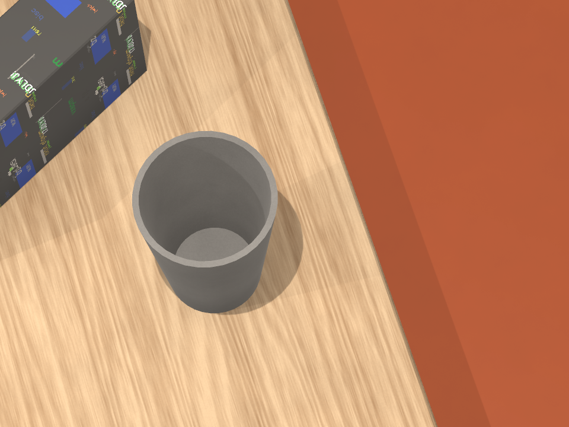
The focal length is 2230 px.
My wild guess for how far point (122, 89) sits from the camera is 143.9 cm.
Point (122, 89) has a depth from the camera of 113.9 cm.
